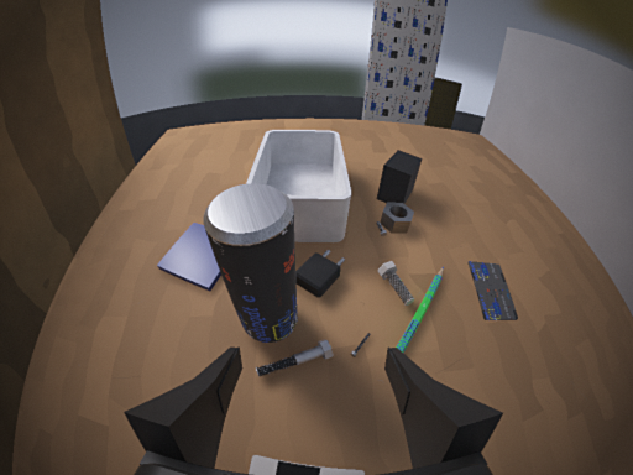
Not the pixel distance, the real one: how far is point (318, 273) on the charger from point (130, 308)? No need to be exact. 0.21m.
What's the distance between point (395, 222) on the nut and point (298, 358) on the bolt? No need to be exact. 0.2m.
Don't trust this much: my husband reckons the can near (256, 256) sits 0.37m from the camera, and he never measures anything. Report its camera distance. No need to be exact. 0.14m.
